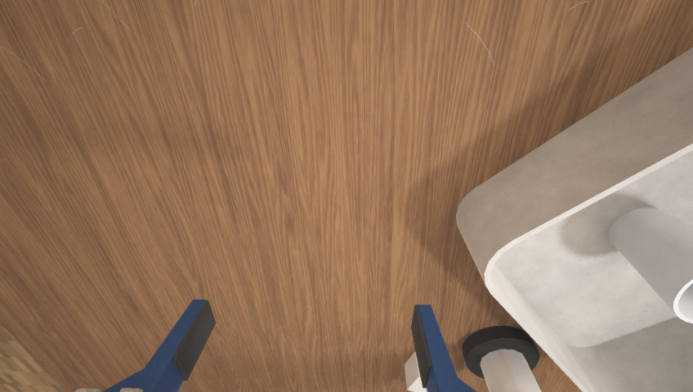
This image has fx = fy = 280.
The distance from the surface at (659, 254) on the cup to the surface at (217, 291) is 45 cm.
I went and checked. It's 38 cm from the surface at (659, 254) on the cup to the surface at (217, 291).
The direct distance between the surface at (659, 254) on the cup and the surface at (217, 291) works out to 38 cm.
